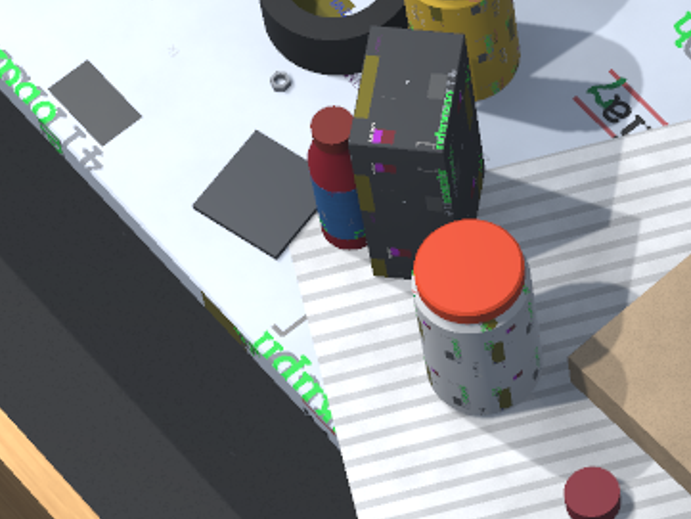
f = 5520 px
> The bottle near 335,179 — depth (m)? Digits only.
3.73
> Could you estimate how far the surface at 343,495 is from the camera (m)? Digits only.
4.44
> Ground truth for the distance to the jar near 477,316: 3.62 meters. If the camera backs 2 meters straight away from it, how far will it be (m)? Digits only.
5.62
